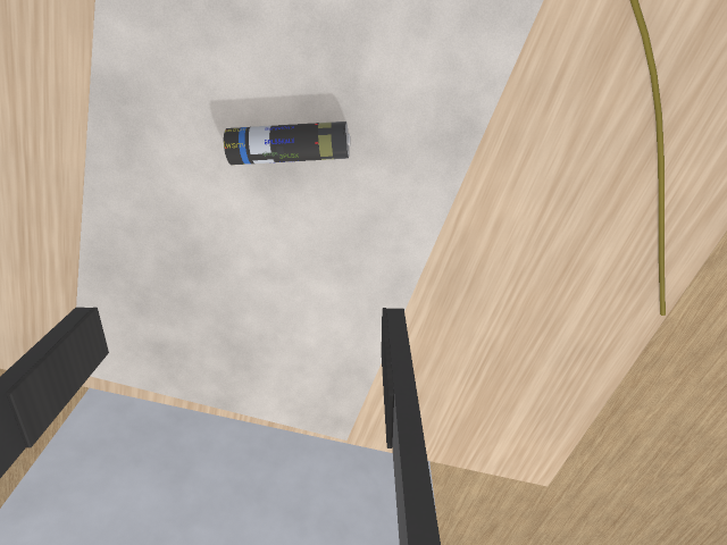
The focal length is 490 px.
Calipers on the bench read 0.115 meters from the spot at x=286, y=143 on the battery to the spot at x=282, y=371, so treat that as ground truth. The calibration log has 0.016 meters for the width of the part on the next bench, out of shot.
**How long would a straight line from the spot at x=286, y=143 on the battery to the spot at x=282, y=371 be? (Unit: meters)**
0.115 meters

